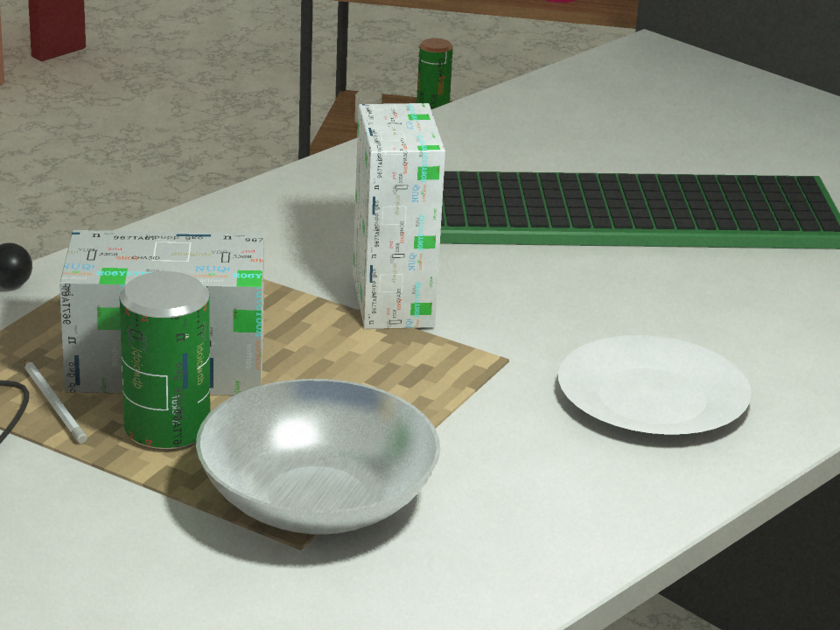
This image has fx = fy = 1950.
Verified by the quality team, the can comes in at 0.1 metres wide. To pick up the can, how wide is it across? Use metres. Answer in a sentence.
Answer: Measured across, the can comes to 0.1 metres.
